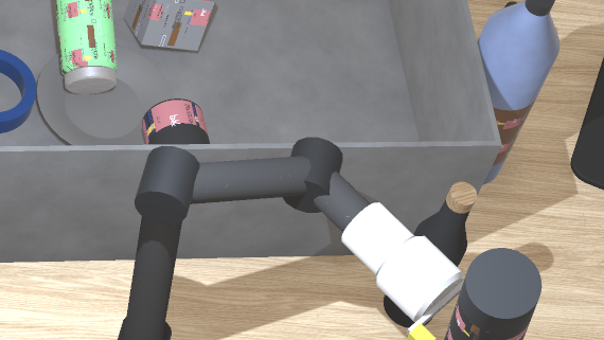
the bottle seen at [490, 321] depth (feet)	11.6
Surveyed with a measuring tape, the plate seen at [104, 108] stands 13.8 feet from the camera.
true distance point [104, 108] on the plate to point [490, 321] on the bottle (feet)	2.5
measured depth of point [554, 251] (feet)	13.9
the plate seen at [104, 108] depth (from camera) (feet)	13.8
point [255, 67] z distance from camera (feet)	14.1
